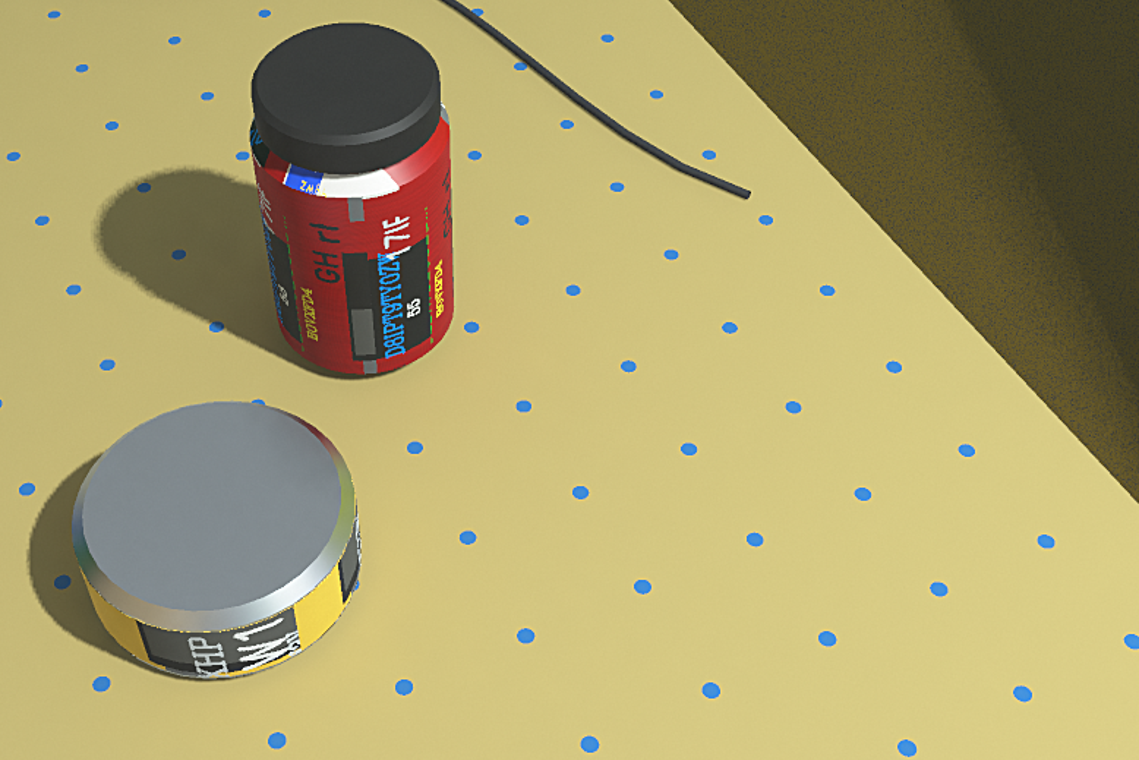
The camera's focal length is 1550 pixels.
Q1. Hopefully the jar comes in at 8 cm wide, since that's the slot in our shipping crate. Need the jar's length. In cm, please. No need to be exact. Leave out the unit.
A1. 11

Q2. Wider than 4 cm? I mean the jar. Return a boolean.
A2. true

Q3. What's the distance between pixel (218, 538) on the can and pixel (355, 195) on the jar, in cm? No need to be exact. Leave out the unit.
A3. 11

